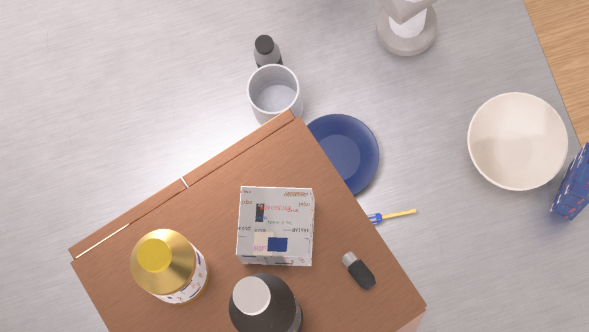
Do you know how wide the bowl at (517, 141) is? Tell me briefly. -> The bowl at (517, 141) has a width of 162 millimetres.
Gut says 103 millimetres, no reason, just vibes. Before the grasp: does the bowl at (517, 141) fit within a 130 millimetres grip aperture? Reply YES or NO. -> NO
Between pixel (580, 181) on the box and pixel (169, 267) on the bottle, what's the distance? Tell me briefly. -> From pixel (580, 181) on the box to pixel (169, 267) on the bottle it is 780 millimetres.
